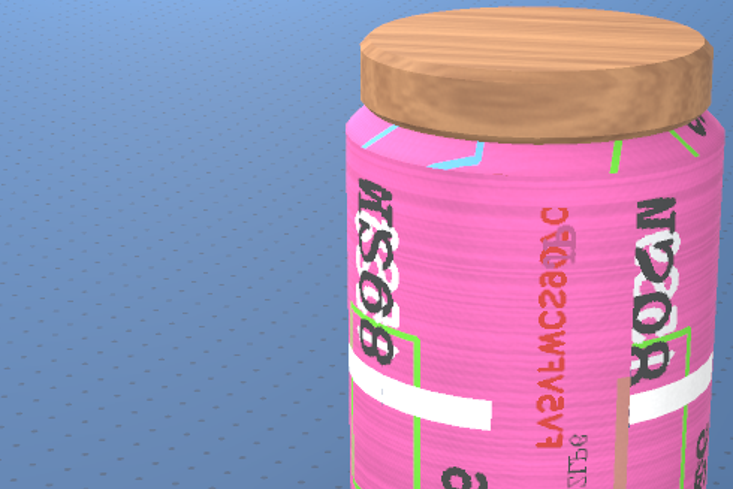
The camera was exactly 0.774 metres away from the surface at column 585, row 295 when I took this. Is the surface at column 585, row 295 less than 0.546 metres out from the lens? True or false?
false
